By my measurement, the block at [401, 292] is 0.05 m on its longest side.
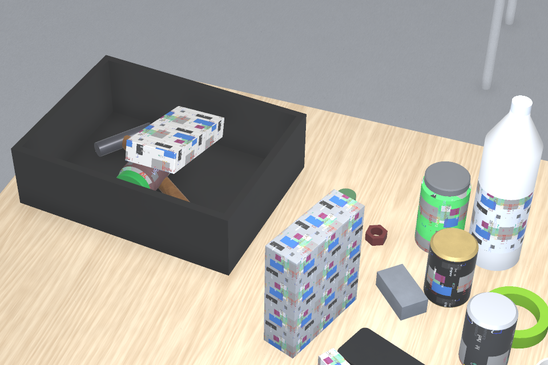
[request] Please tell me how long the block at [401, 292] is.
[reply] 0.05 m
